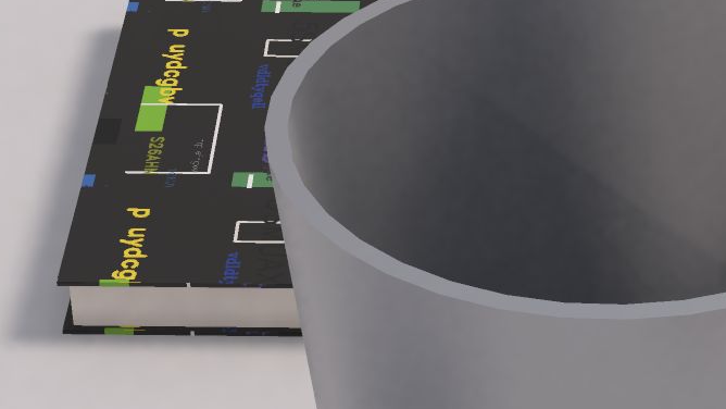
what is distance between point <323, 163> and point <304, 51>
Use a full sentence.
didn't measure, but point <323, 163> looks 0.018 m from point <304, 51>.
A string stretched from point <323, 163> to point <304, 51> would measure 0.016 m.
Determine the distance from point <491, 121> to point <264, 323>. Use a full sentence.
The distance from point <491, 121> to point <264, 323> is 0.122 m.
